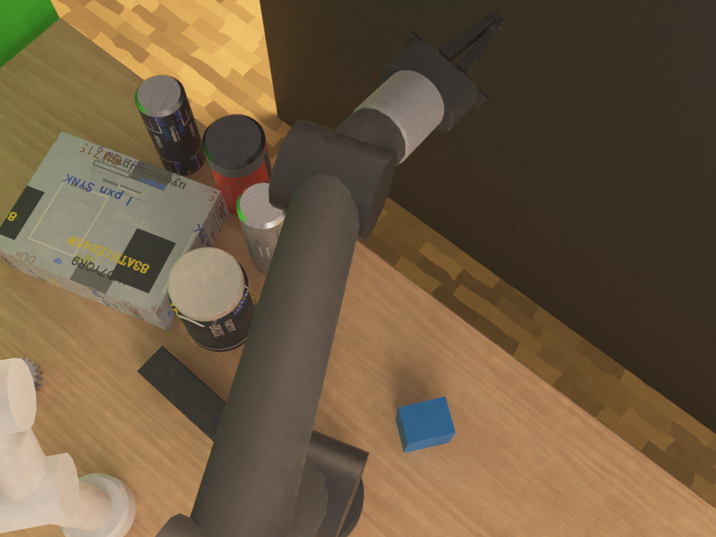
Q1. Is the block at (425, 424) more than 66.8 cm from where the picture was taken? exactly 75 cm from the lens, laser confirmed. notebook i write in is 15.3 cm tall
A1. yes

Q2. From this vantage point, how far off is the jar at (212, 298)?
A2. 73.6 cm

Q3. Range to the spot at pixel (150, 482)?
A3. 78.4 cm

